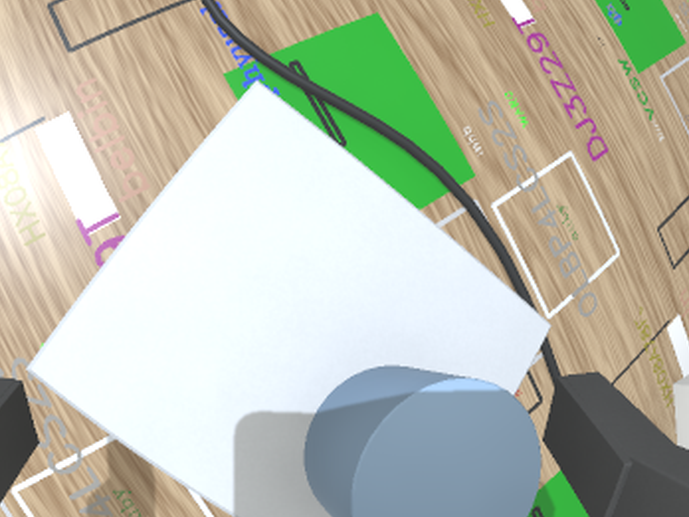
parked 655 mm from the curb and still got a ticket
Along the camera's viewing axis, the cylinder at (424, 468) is 74 mm out.
